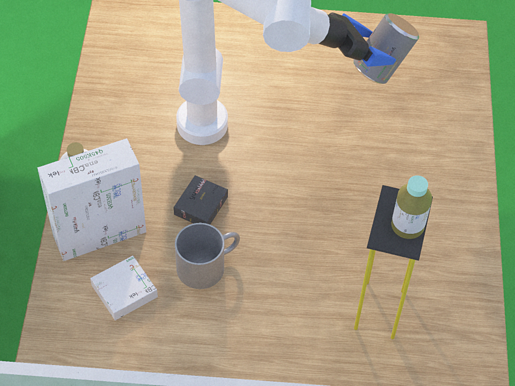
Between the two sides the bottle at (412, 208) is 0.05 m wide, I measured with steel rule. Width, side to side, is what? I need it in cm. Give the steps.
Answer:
True span = 5.0 cm (your figure)
Answer: 5.0 cm
